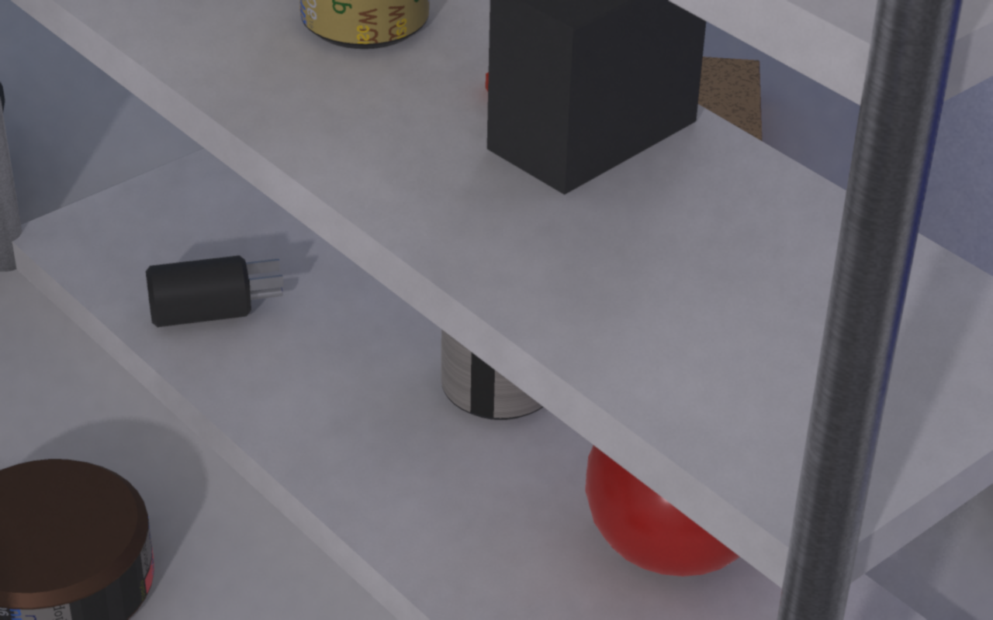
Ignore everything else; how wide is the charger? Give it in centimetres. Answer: ~2.9 centimetres
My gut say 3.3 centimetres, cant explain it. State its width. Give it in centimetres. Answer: ~2.9 centimetres
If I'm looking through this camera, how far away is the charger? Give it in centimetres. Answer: ~89.8 centimetres
